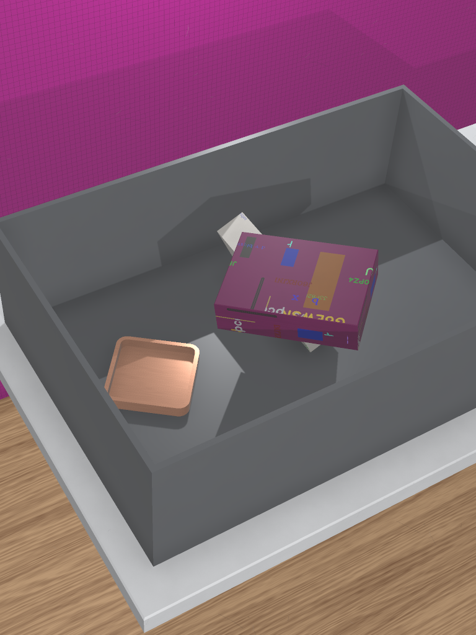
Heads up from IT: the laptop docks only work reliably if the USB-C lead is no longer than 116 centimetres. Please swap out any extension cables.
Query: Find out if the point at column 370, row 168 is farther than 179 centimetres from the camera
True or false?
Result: False.
